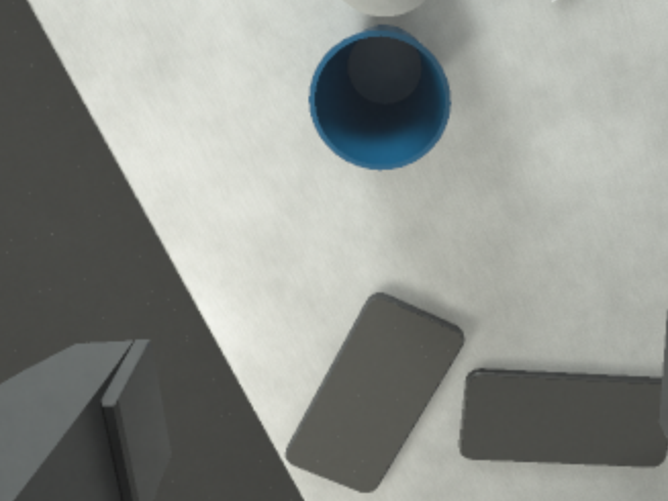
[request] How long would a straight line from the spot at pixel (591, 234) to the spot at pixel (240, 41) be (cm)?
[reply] 26.4 cm.
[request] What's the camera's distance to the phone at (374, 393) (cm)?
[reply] 61.4 cm.
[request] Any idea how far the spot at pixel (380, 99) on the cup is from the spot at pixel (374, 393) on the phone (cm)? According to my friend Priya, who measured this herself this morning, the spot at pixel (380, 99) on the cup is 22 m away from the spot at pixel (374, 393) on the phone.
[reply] Roughly 21.5 cm. The 22 m figure must have the wrong number or unit.
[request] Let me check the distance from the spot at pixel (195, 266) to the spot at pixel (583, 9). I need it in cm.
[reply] 30.9 cm.
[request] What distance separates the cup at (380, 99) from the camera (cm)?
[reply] 53.4 cm.
